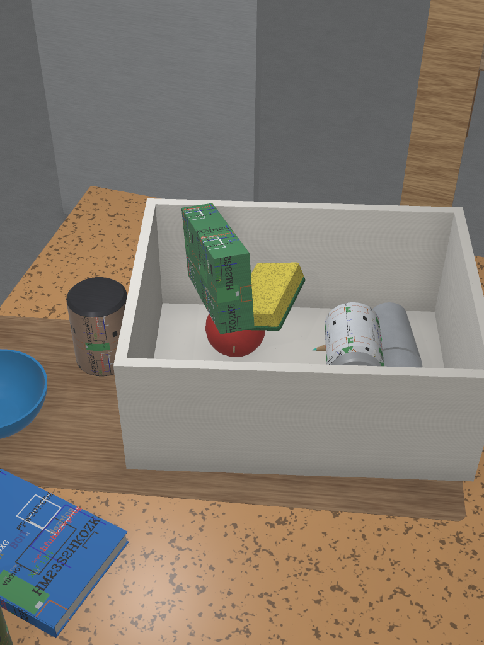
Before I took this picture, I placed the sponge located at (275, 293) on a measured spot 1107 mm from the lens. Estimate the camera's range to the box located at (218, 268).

1005 mm.

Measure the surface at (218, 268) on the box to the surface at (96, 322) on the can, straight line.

188 mm.

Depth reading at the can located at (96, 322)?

1102 mm.

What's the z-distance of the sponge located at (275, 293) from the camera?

1107 mm.

